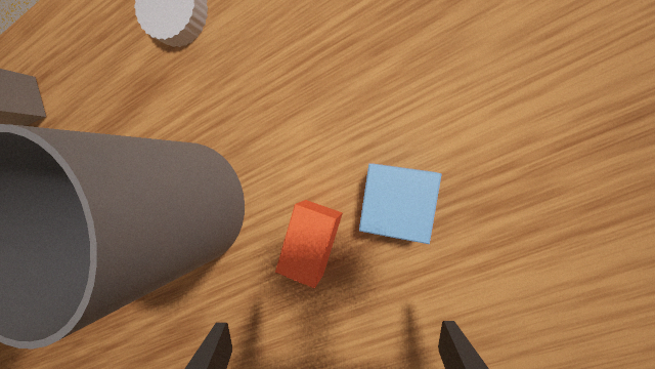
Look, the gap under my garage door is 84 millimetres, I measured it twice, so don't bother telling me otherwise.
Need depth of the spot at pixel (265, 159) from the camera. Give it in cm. 19.8 centimeters
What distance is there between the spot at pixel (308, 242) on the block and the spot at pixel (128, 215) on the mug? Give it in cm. 9 centimeters
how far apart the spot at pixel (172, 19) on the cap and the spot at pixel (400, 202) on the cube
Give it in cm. 18.8 centimeters
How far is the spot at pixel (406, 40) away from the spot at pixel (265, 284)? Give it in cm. 18.3 centimeters
